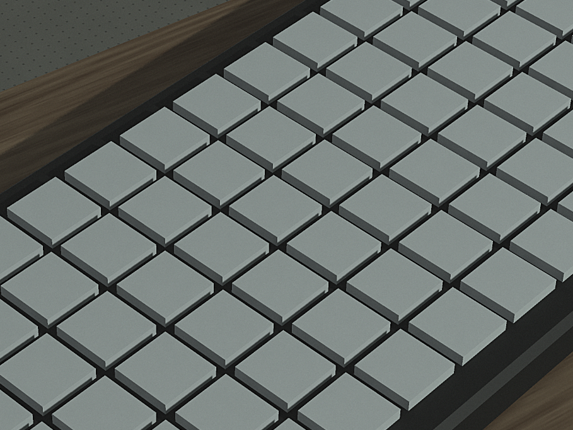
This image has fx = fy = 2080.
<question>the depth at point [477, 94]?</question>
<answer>54 cm</answer>
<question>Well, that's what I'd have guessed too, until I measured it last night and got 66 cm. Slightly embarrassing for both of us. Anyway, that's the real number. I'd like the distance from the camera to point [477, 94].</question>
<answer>66 cm</answer>
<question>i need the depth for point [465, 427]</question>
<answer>57 cm</answer>
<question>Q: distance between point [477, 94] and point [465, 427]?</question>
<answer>13 cm</answer>
